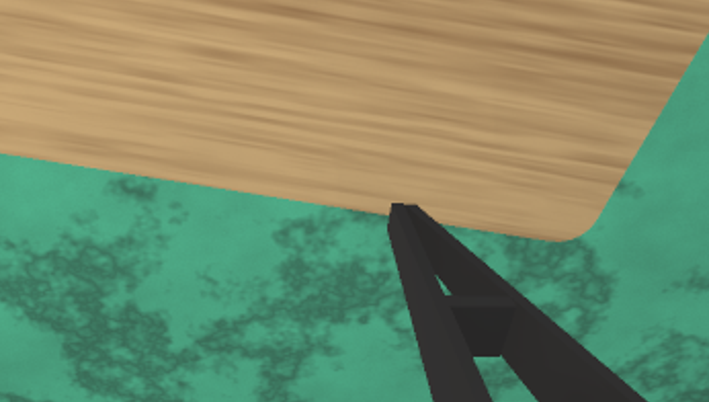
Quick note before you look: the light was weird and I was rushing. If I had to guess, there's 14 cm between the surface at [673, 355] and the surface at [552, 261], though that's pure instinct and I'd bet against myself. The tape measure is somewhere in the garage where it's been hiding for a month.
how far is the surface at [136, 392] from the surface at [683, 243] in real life About 28.4 cm, straight-line.
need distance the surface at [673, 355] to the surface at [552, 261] They're about 10 cm apart.
